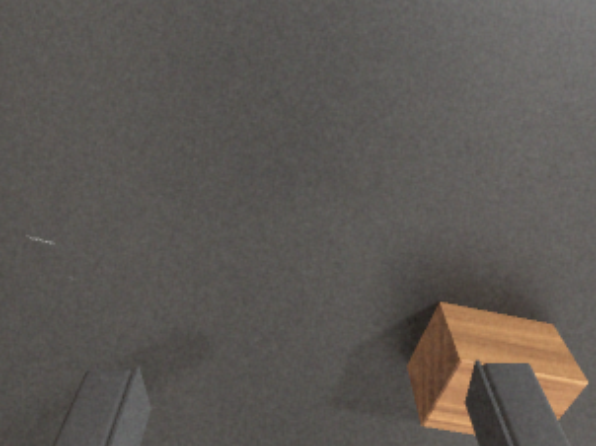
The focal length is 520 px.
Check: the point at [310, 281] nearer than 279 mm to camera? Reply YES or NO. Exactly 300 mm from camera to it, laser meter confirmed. NO
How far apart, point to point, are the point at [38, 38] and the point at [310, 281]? 177 mm
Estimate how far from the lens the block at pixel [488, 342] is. 282 mm
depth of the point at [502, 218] 280 mm
